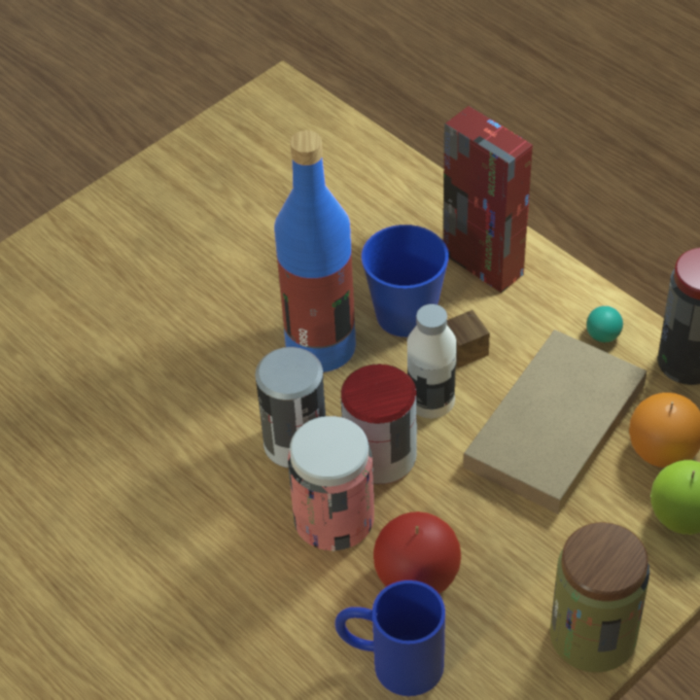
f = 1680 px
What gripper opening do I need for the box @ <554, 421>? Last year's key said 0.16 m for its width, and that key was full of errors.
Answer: Around 0.12 m.
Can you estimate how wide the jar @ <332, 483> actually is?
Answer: Around 0.08 m.
